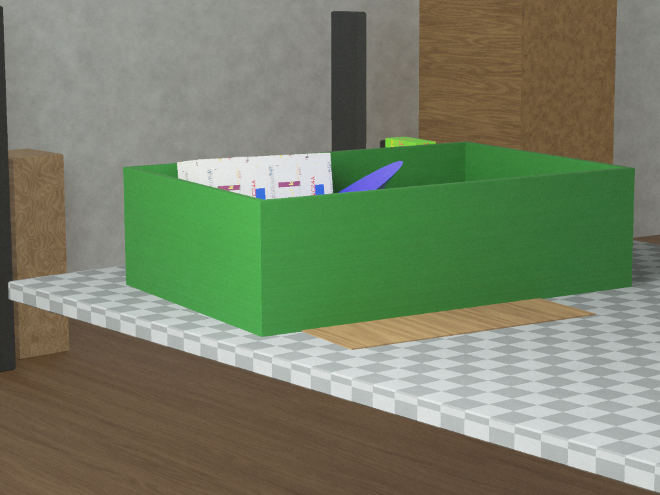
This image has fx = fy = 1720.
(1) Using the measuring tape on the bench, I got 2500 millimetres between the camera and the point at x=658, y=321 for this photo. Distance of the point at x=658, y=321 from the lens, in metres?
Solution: 2.5 m.
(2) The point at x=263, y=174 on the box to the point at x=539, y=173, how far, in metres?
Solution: 0.49 m.
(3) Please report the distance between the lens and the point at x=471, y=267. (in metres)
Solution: 2.59 m.
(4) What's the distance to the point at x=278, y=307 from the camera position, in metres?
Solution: 2.42 m.
